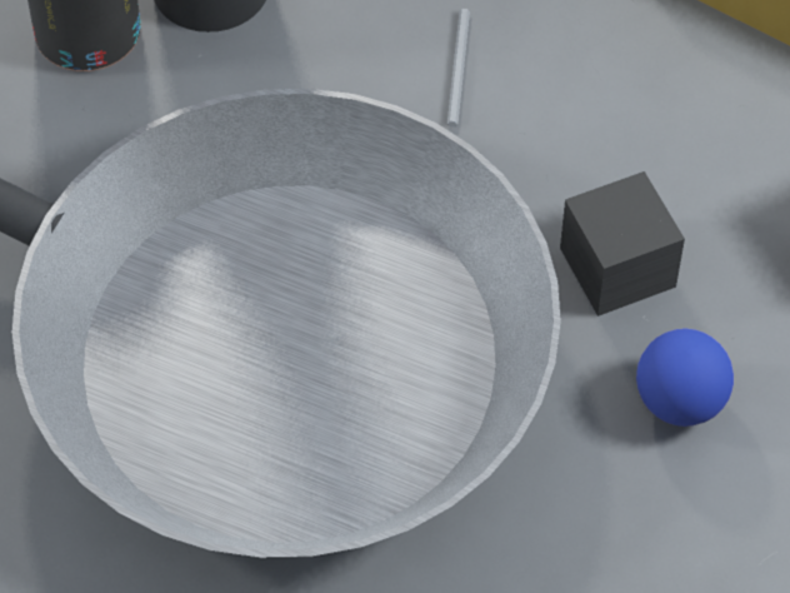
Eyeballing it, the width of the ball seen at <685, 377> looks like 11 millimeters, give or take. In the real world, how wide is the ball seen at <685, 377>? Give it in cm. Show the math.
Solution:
Depth ≈ 105.3 cm
Edges: (636, 377), (733, 377)
Apparent size = 733 - 636 = 97 px
Focal length ≈ 2410 px
Physical size = depth × apparent size / focal length = 105.3 × 97 / 2410 = 4.2 cm
